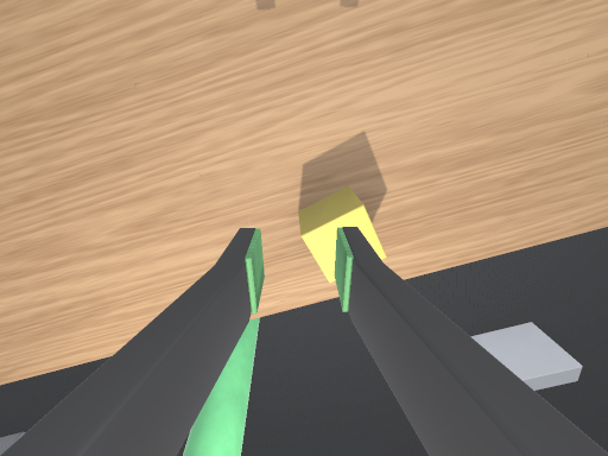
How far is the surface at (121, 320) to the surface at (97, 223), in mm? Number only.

111

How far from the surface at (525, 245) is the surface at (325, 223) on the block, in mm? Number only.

222

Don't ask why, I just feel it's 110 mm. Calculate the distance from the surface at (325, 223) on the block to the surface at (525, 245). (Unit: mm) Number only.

222

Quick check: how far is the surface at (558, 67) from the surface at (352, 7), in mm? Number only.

159

